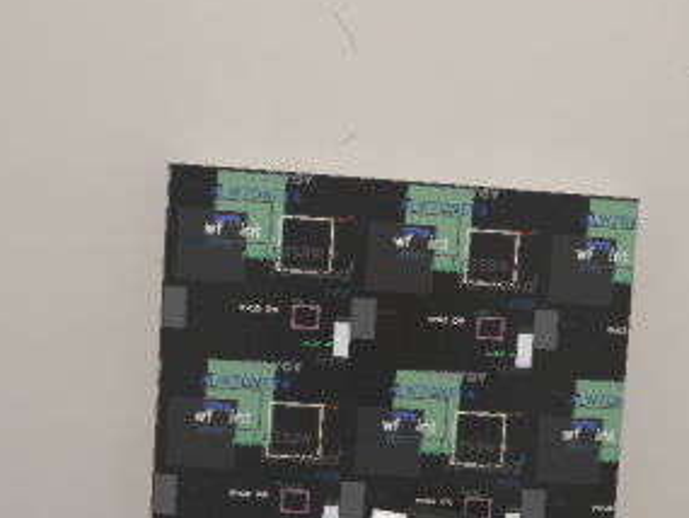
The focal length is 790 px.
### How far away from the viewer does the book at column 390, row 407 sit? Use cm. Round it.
About 26 cm.

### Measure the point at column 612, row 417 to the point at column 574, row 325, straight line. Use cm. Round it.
About 3 cm.

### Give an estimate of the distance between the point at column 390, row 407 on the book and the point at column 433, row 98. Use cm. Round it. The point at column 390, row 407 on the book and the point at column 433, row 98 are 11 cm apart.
11 cm.

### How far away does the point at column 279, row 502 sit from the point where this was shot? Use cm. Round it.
About 27 cm.

